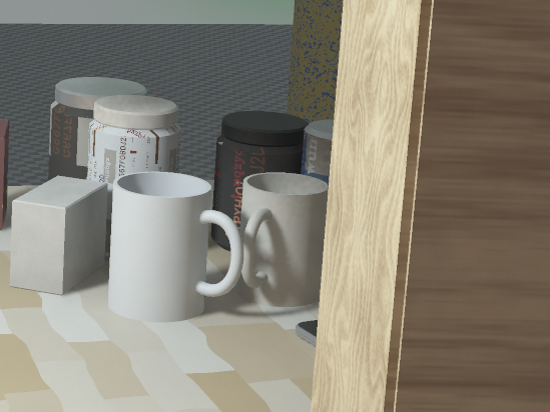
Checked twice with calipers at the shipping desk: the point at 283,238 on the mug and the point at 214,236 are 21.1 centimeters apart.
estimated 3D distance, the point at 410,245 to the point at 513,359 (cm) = 9.8
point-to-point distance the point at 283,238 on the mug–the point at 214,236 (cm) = 21.1
